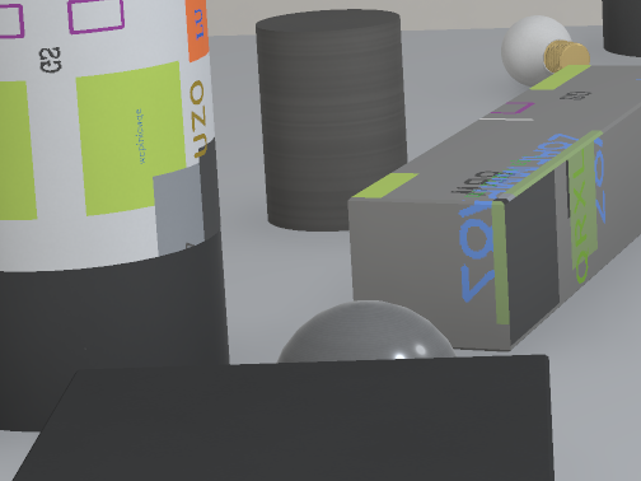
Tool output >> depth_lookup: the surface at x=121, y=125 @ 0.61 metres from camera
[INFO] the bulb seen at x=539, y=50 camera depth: 1.027 metres.
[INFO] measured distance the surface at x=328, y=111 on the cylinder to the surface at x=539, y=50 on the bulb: 0.239 metres.
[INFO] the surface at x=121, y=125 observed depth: 0.61 metres.
